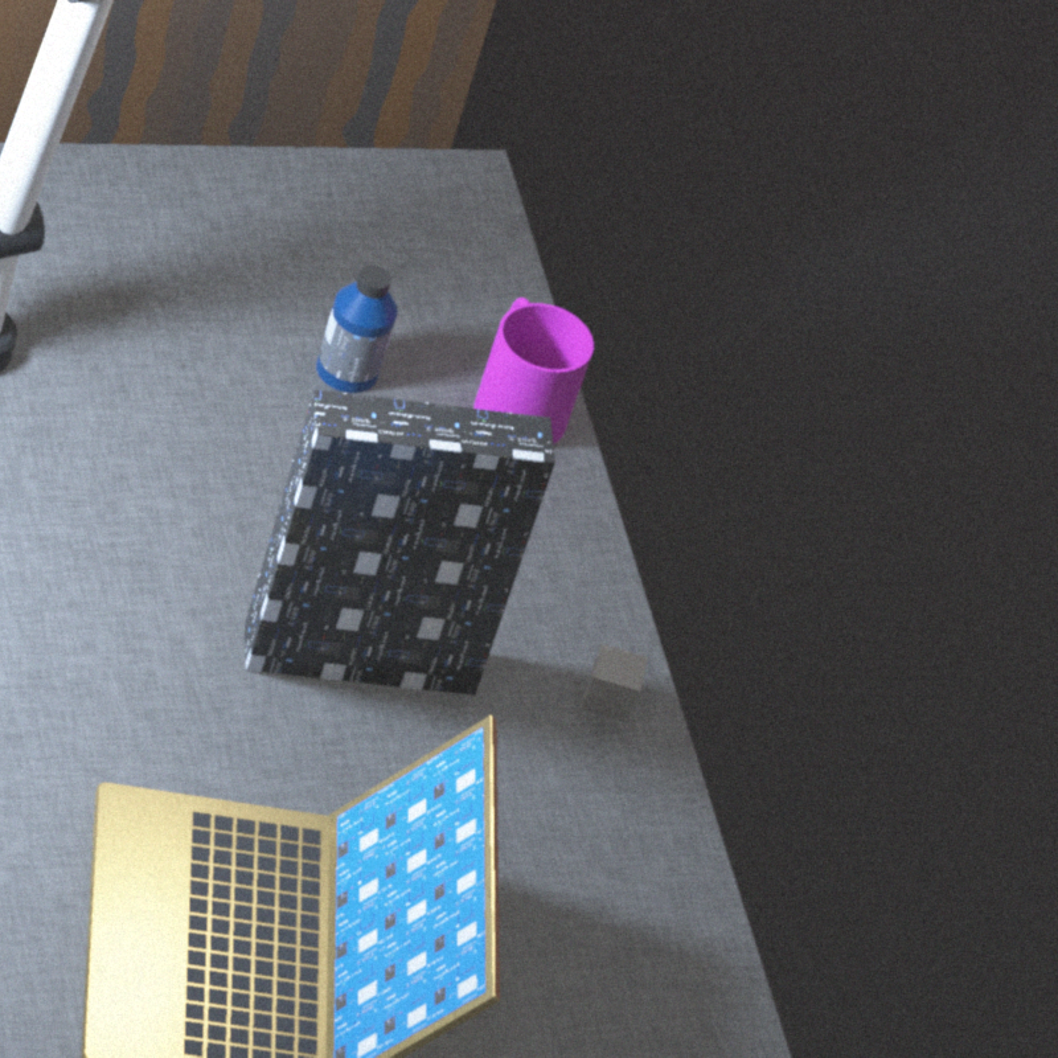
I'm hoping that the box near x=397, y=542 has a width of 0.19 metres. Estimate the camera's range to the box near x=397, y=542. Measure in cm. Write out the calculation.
Physical size ≈ 21.6 cm
Endpoints: (280, 508), (514, 578)
Size in pixels = √((514 − 280)² + (578 − 508)²) = 244 px
Focal length ≈ 5720 px
Distance = focal length × physical size / size in pixels = 5720 × 21.6 / 244 = 506.4 cm
